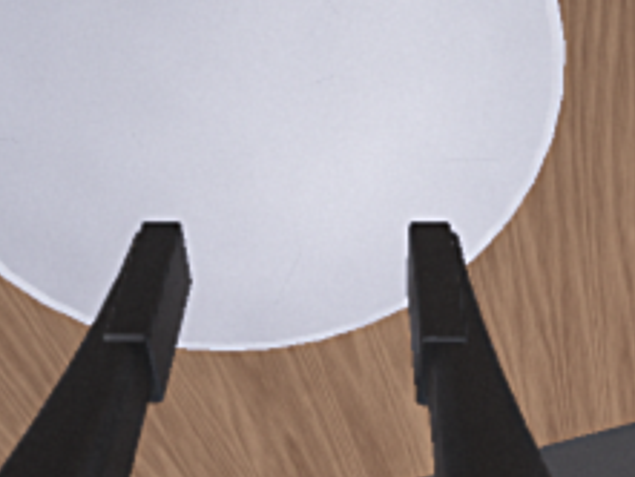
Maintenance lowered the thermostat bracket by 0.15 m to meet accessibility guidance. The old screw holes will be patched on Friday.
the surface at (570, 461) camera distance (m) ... 0.39
